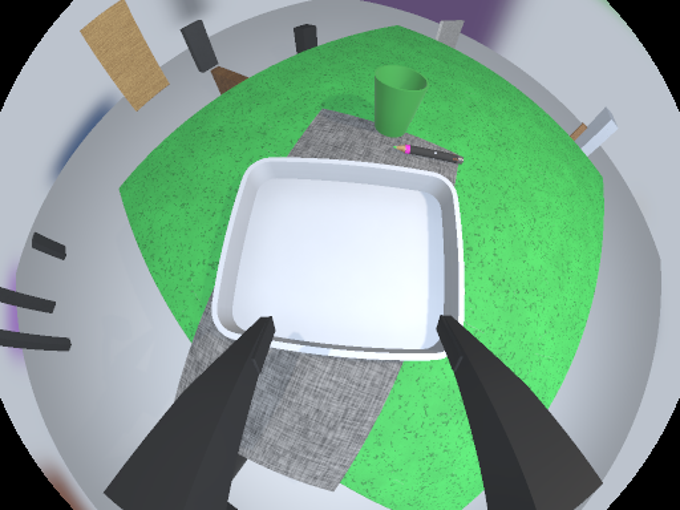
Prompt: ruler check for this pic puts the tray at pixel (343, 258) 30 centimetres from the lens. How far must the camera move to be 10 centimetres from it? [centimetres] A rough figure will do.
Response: 20

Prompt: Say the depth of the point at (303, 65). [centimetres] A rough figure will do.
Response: 44

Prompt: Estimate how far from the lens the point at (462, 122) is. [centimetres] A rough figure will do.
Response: 39

